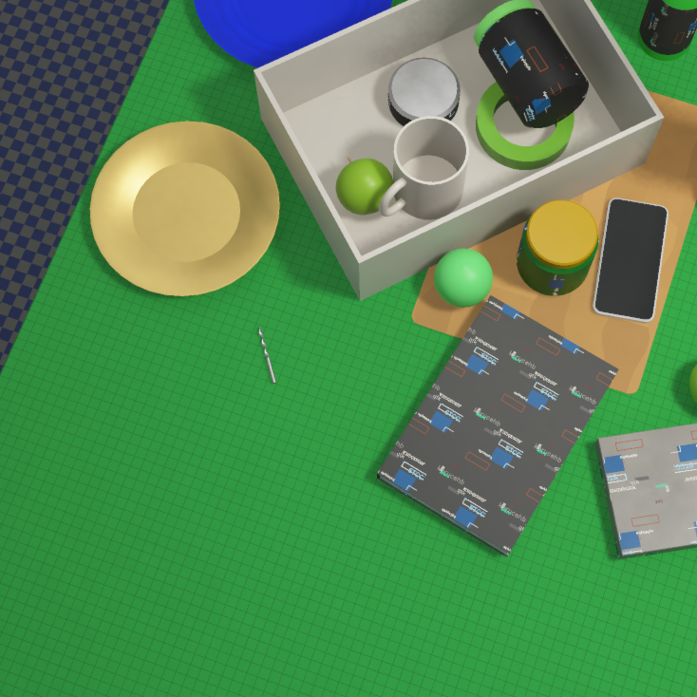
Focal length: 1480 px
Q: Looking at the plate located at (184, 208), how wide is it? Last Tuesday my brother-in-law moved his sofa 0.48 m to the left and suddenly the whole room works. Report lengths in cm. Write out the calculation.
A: Depth ≈ 171.4 cm
Endpoints: (90, 208), (278, 208)
Size in the image = 278 - 90 = 188 px
Real size = depth * size in the image / focal length = 171.4 * 188 / 1480 = 21.8 cm
